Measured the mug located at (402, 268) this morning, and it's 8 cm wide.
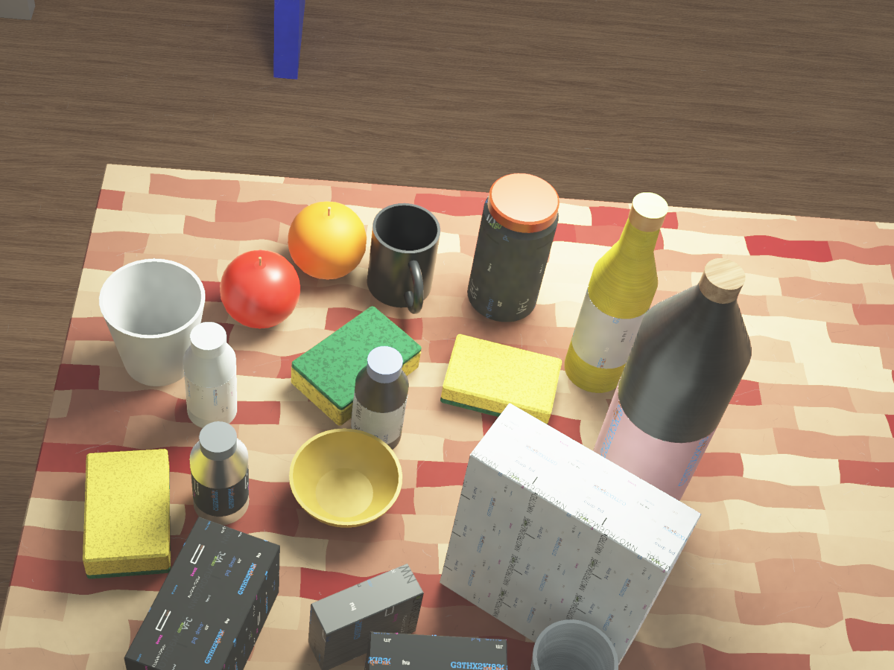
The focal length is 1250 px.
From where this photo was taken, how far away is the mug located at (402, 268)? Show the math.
Real size: about 8.0 cm (given)
Endpoints: (369, 252), (435, 262)
Apparent size = sqrt((435 - 369)^2 + (262 - 252)^2) = 67 px
Distance = focal length * real size / apparent size = 1250 * 8.0 / 67 = 149.3 cm
